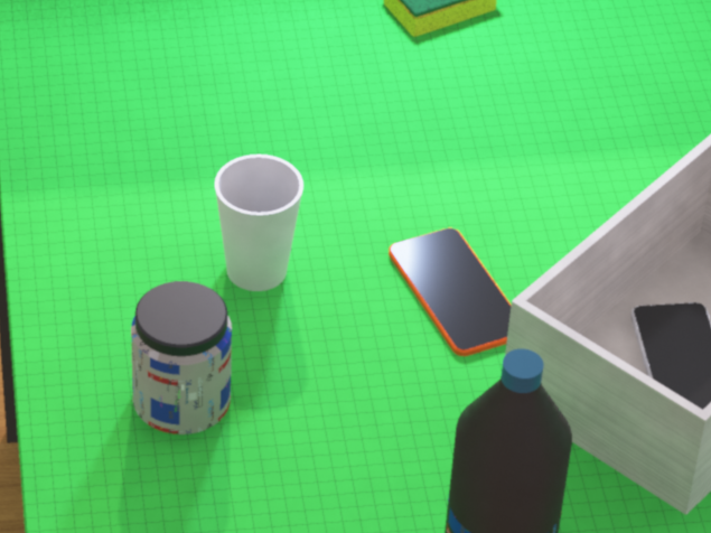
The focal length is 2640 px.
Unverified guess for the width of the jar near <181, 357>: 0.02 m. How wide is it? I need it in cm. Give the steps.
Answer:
Distance from the camera: about 226.6 cm
Endpoints: (132, 357), (231, 357)
Span in the image = 231 - 132 = 99 px
Physical span = distance from the camera * span in the image / focal length = 226.6 * 99 / 2640 = 8.5 cm
